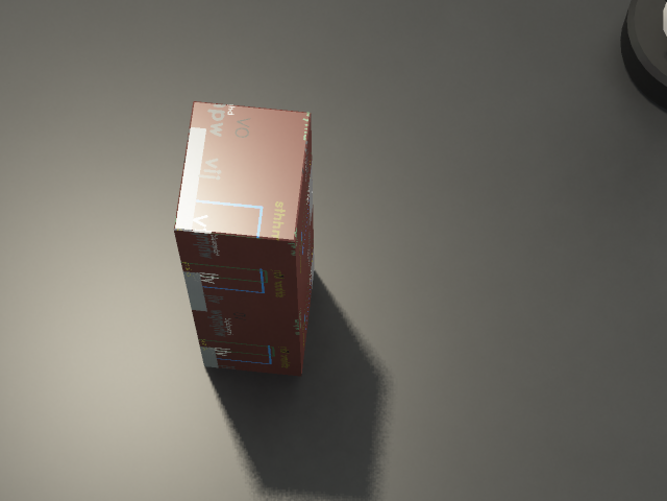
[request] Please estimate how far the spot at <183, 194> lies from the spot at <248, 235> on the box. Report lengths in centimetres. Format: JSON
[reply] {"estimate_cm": 3.9}
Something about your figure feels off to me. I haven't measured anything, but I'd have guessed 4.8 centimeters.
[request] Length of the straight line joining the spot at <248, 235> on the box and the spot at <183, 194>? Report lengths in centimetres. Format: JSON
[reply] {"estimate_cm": 3.9}
